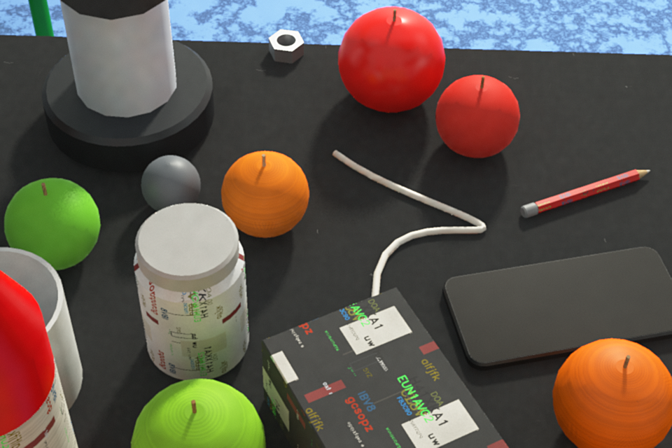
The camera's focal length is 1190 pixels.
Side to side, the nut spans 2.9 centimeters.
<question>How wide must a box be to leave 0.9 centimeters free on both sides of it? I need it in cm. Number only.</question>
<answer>4.7</answer>
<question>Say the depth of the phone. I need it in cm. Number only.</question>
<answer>83.2</answer>
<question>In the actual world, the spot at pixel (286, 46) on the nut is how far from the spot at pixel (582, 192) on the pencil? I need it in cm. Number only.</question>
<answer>28</answer>
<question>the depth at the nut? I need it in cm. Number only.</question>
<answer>100.7</answer>
